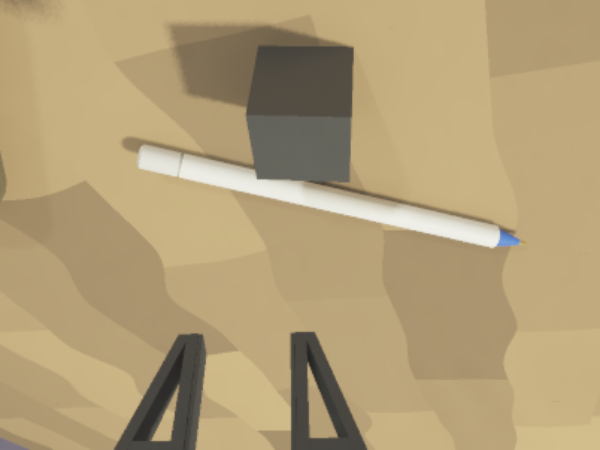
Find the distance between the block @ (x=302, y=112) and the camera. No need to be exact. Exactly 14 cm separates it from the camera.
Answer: 14 cm.
